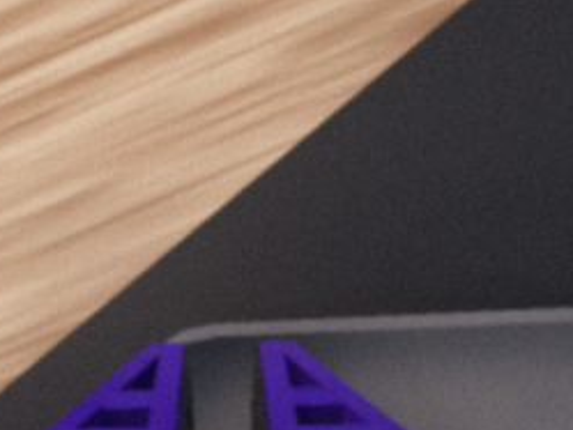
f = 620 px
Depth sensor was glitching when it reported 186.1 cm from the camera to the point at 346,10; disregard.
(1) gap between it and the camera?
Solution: Depth: 15.3 cm.
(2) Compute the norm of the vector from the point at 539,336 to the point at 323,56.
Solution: Around 7.8 cm.
